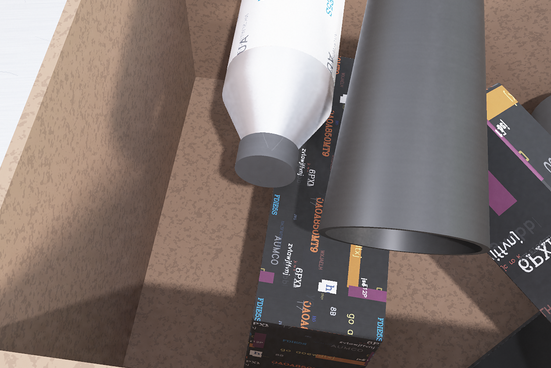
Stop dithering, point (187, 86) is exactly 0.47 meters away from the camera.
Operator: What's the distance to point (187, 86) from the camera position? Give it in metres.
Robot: 0.47 meters.
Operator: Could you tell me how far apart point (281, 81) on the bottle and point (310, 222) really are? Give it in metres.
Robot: Approx. 0.06 meters.
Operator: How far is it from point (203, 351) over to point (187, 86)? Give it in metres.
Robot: Approx. 0.17 meters.
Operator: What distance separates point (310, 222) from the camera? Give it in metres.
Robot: Approx. 0.33 meters.
